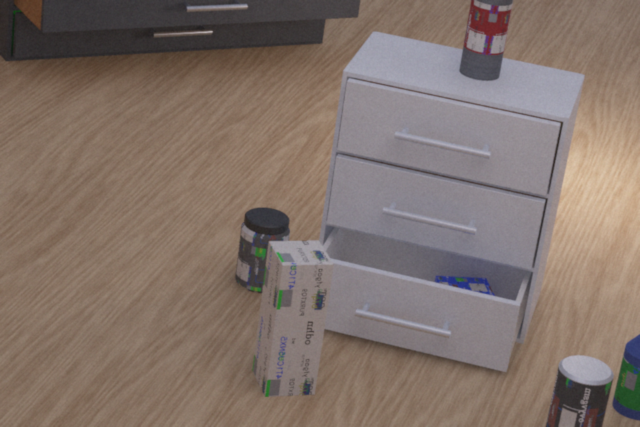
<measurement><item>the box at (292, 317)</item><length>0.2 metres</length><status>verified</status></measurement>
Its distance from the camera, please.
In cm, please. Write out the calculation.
Physical size = 20.0 cm (given)
Edges: (282, 396), (302, 241)
Size in the image = √((302 − 282)² + (396 − 241)²) = 156 px
Focal length ≈ 1750 px
Depth = focal length × physical size / size in the image = 1750 × 20.0 / 156 = 224.4 cm
